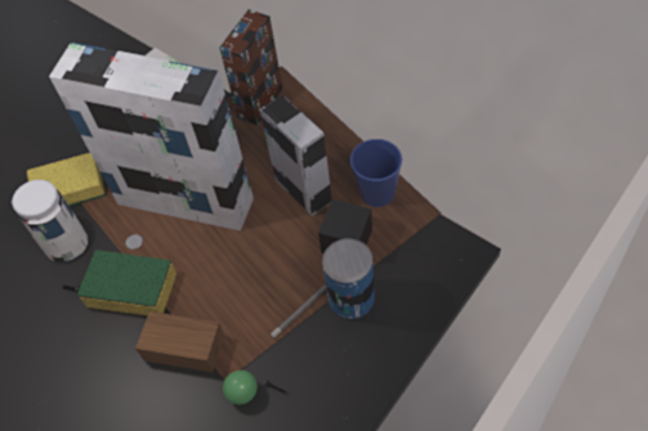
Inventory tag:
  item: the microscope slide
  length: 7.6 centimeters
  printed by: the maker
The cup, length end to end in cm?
10.2 centimeters
